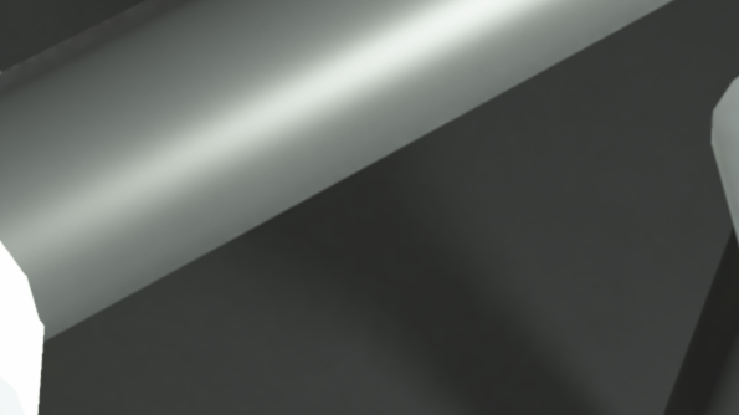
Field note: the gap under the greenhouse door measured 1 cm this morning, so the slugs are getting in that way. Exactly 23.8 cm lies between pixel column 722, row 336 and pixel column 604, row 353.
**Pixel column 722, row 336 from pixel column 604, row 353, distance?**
23.8 cm.

